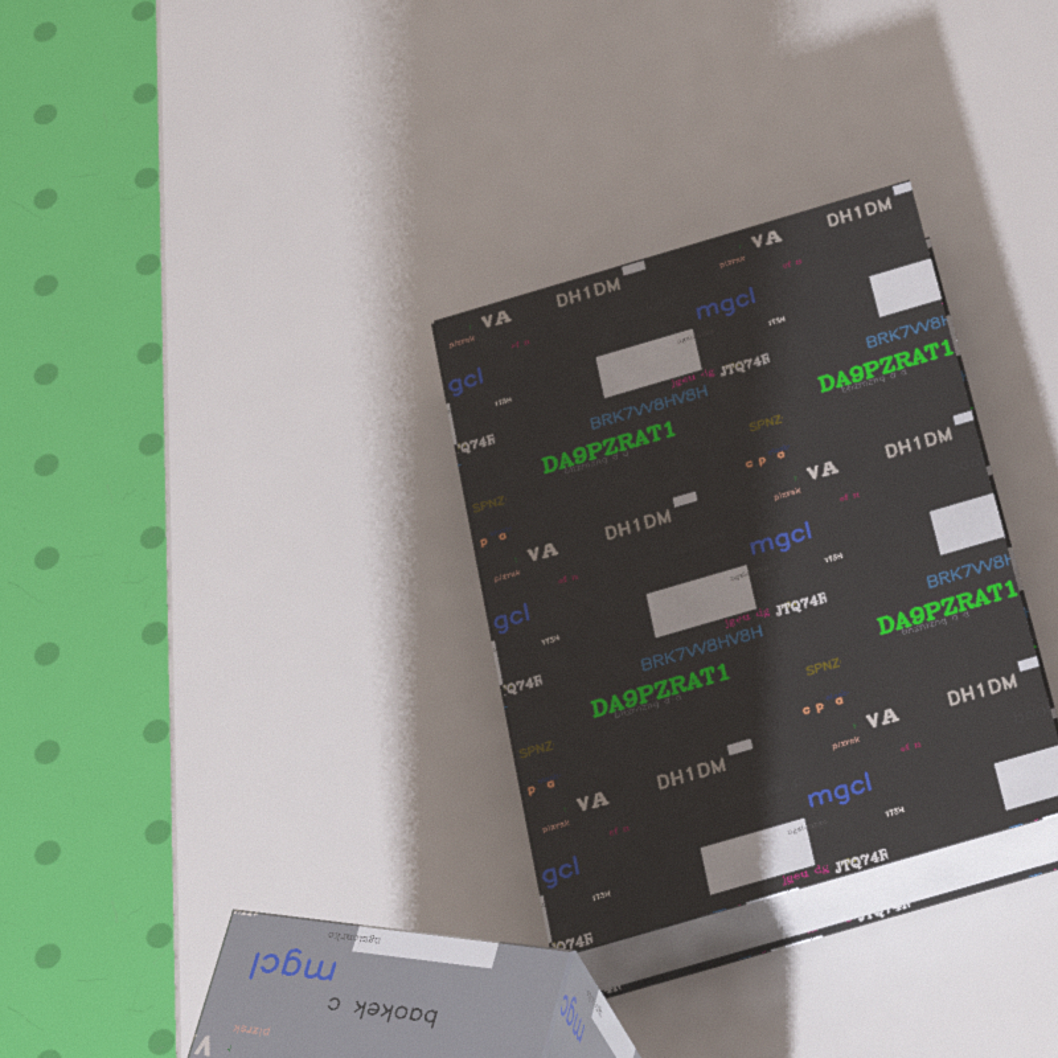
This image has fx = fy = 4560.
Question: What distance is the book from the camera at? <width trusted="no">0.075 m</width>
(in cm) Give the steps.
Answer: True size ≈ 12.9 cm
Opposite edges: (494, 659), (1006, 523)
Size in pixels = √((1006 - 494)² + (659 - 523)²) = 530 px
Depth = focal length × true size / size in pixels = 4560 × 12.9 / 530 = 111.0 cm
